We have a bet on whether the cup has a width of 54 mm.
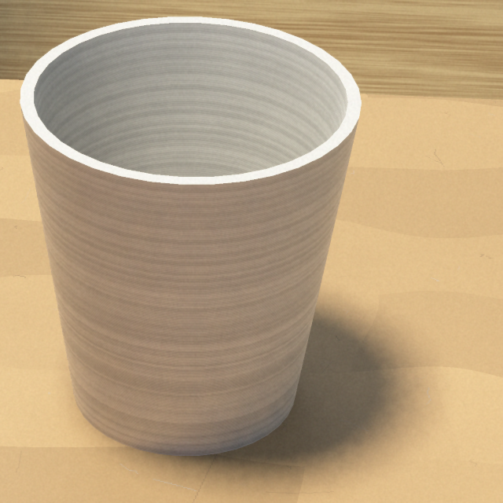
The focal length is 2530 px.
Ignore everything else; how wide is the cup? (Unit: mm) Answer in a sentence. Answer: In reality, the cup is 67 mm wide.
